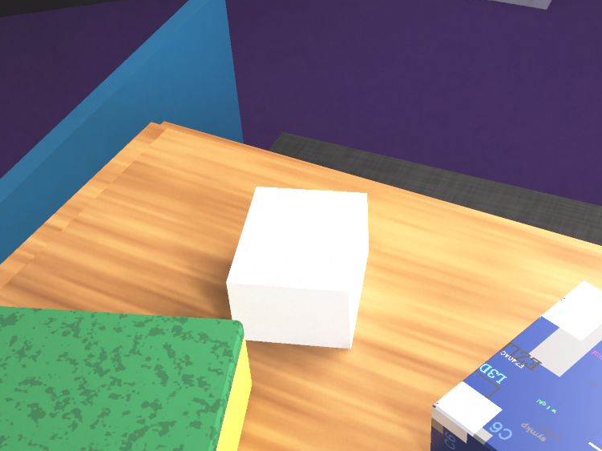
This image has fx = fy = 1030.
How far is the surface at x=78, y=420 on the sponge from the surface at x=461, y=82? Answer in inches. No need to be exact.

Close to 103 inches.

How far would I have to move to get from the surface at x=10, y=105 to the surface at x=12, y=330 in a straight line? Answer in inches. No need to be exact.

It comes to 106 inches.

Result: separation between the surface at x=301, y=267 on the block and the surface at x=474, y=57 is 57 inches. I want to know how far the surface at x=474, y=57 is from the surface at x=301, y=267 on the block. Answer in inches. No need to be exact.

Using the given value, 57 inches.

